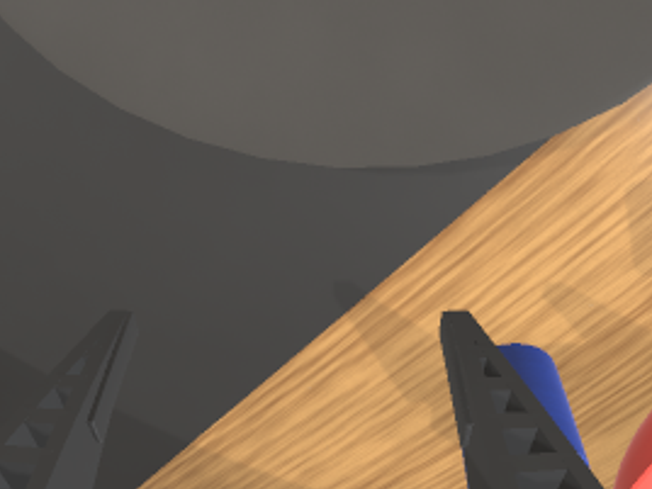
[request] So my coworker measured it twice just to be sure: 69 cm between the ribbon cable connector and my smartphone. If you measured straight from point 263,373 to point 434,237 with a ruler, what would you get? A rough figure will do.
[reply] 9 cm.
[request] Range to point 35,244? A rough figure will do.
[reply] 20 cm.
